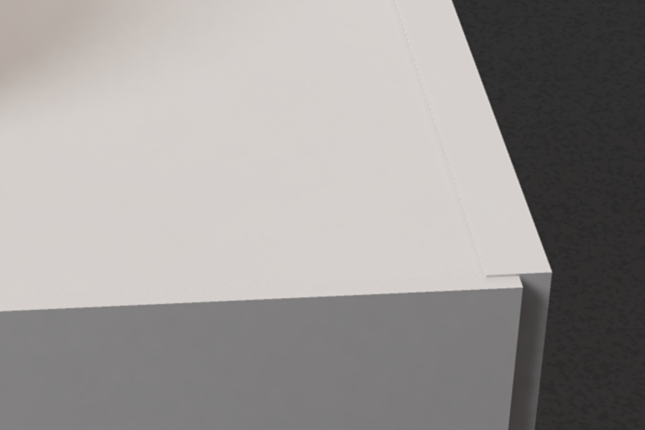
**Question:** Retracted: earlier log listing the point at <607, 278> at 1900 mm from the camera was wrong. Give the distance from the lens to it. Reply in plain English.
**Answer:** Roughly 1415 mm from the viewpoint.

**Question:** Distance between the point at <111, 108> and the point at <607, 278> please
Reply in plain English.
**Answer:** Just about 950 mm.

